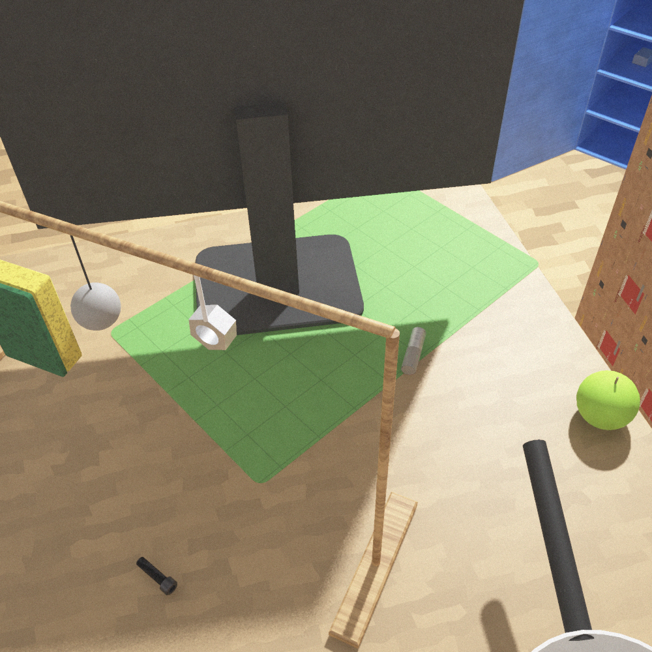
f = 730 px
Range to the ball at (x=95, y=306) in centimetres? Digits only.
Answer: 58.2
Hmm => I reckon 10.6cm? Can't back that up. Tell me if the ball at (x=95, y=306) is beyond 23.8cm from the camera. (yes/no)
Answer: Yes.
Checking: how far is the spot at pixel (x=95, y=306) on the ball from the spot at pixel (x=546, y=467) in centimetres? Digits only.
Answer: 42
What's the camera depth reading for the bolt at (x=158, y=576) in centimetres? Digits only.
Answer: 71.1
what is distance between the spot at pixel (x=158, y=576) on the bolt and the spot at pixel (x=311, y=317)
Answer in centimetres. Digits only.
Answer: 37.4
